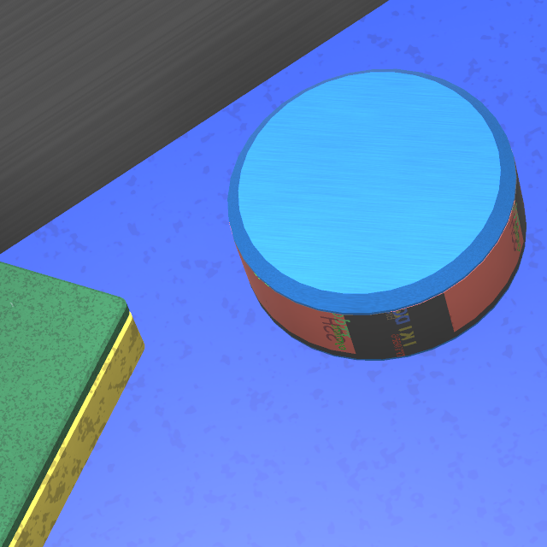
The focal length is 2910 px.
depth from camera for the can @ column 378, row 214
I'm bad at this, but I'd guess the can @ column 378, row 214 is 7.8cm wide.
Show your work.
Real size ≈ 8.3 cm
Endpoints: (240, 256), (517, 173)
Size in pixels = sqrt((517 - 240)^2 + (256 - 173)^2) = 289 px
Depth = focal length * real size / size in pixels = 2910 * 8.3 / 289 = 83.6 cm
